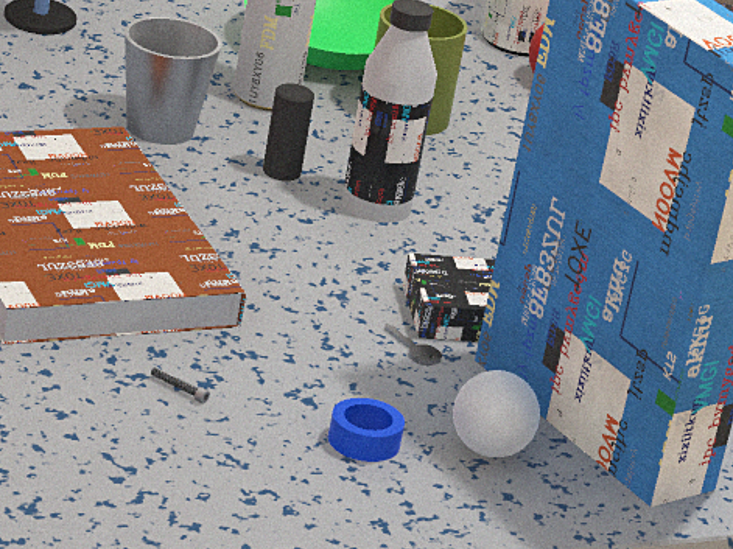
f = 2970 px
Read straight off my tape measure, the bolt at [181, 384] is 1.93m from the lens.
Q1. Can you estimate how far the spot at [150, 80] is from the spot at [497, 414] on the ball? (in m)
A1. 0.47m

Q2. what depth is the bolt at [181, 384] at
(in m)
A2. You said it's 1.93m.

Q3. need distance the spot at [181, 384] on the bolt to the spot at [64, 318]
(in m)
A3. 0.1m

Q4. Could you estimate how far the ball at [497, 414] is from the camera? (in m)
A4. The camera is 1.89m from the ball at [497, 414].

